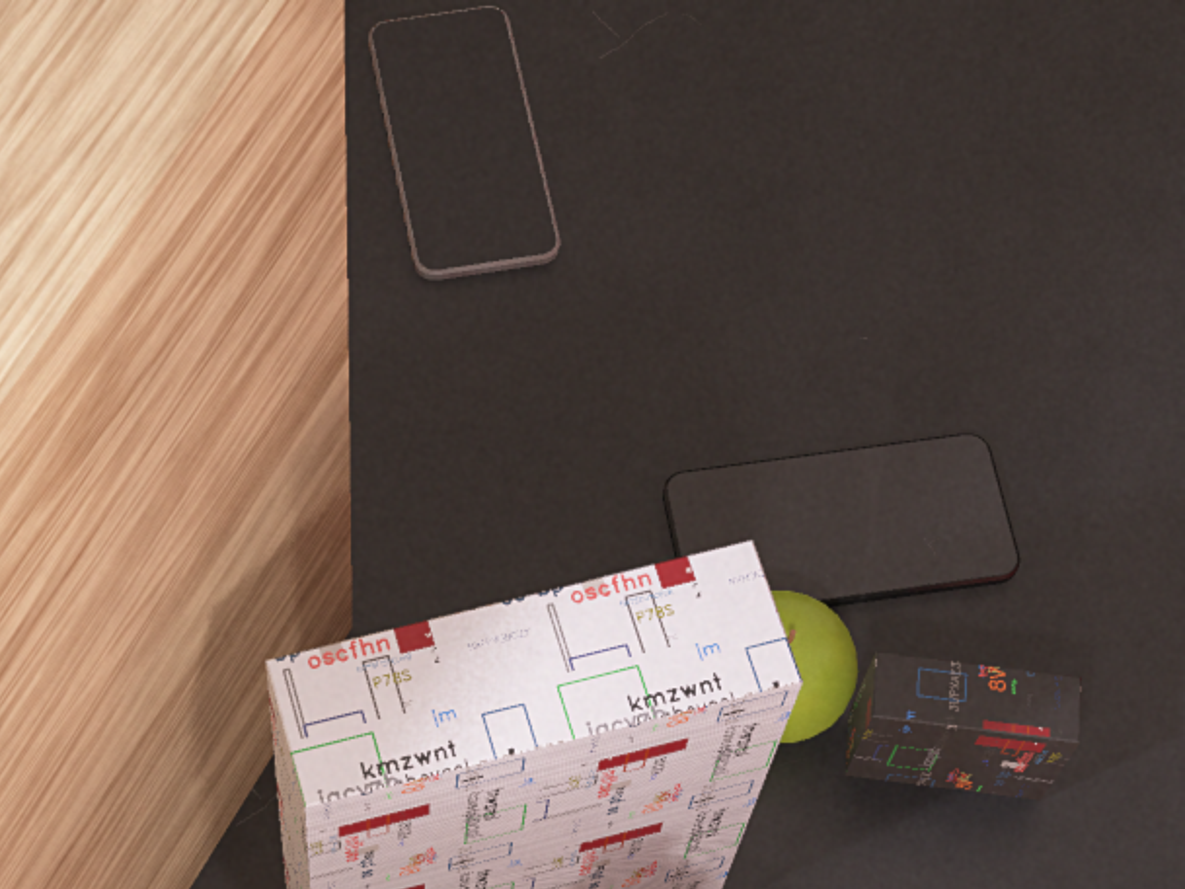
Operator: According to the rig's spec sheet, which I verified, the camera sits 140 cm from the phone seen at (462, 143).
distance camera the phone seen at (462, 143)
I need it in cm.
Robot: 140cm.
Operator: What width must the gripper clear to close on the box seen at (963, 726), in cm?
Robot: 10cm.
